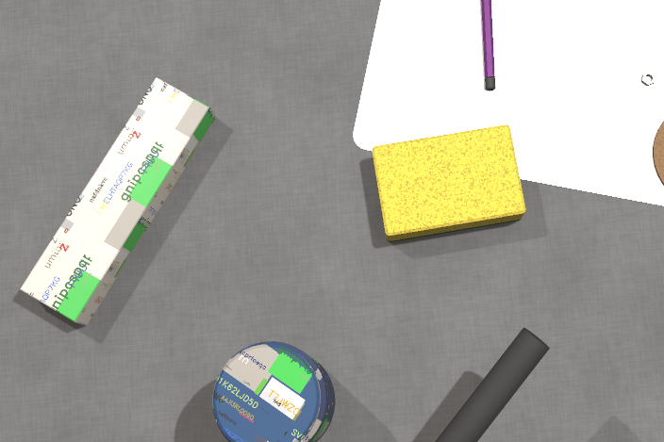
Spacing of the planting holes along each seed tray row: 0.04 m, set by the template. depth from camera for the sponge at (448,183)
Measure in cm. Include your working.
Real size ≈ 10.8 cm
Opposite edges: (379, 194), (518, 171)
Size in pixels = sqrt((518 - 379)^2 + (194 - 171)^2) = 141 px
Focal length ≈ 1260 px
Depth = focal length * real size / size in pixels = 1260 * 10.8 / 141 = 96.5 cm
